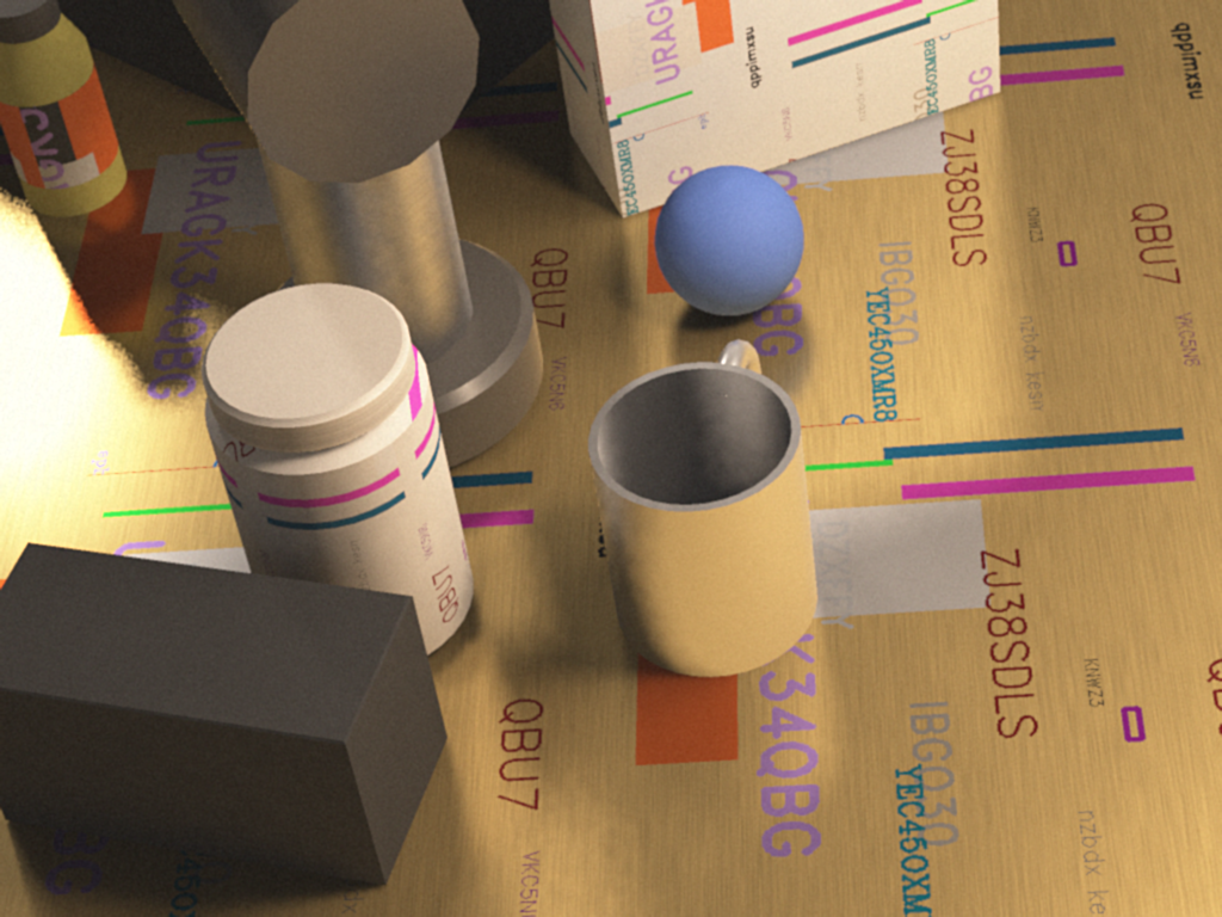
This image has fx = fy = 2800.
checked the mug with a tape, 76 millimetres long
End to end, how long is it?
It's 76 millimetres, as stated.
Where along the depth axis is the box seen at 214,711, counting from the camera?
That's 625 millimetres.
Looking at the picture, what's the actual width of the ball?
40 millimetres
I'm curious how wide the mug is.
49 millimetres
